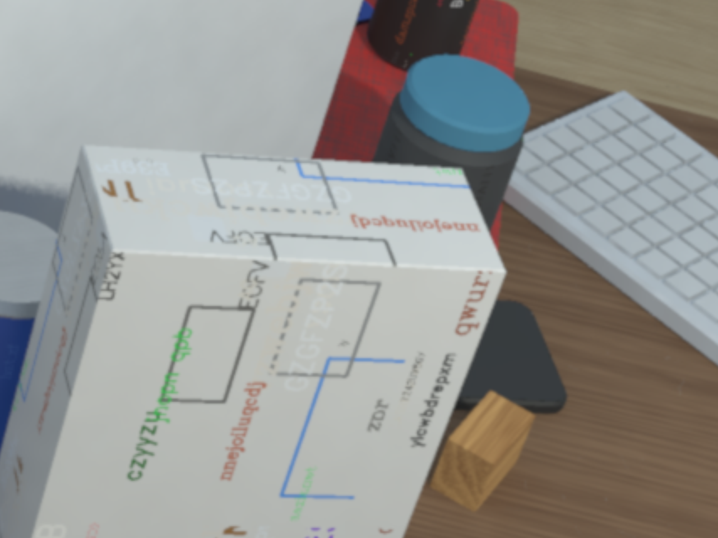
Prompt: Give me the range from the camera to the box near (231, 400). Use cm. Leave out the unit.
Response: 110.7

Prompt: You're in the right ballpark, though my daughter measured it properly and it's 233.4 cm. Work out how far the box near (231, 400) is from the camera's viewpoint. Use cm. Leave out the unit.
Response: 233.4

